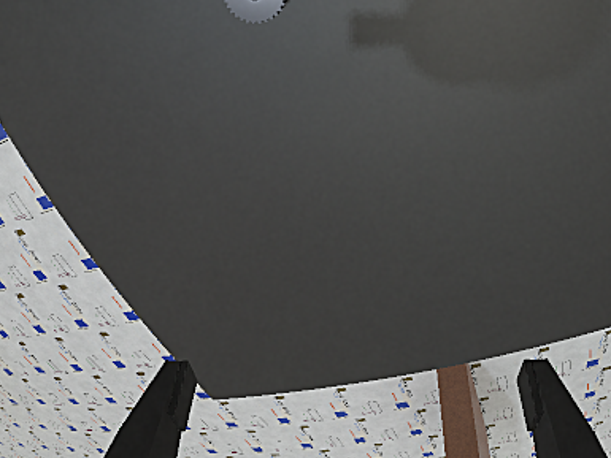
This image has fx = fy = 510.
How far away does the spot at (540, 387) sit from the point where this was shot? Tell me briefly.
Roughly 9.8 centimetres from the viewpoint.

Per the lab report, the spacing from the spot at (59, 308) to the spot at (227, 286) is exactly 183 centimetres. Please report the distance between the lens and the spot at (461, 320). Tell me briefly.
The camera is 40.5 centimetres from the spot at (461, 320).

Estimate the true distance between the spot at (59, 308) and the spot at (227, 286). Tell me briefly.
183 centimetres, as you mentioned.

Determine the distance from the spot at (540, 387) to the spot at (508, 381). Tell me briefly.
212.2 centimetres

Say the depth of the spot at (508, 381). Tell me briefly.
Depth: 196.7 centimetres.

